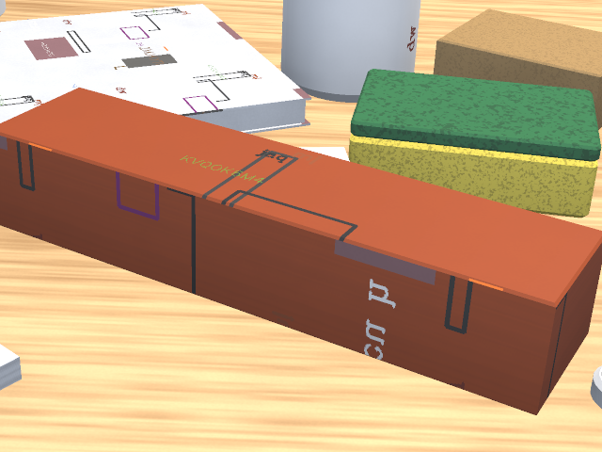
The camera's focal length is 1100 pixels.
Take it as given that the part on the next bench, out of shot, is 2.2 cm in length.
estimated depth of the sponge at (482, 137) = 40.1 cm
